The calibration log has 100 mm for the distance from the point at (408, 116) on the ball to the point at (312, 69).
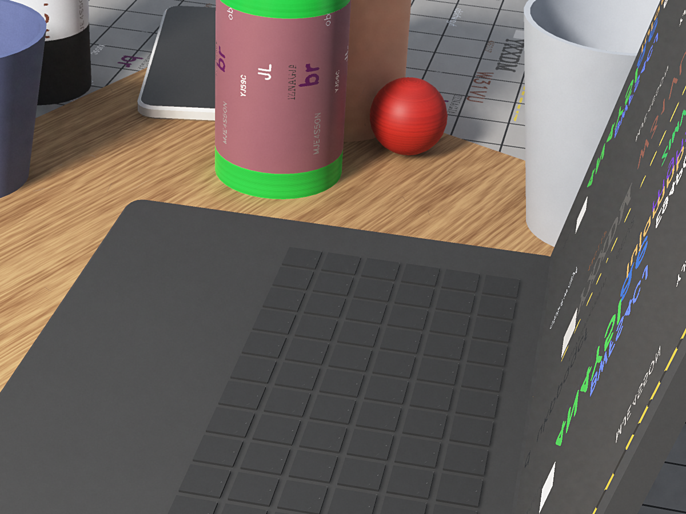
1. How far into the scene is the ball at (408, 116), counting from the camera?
1052 mm
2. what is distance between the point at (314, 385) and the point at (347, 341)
45 mm
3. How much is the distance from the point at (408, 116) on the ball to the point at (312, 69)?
100 mm
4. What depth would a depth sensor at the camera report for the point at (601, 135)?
923 mm
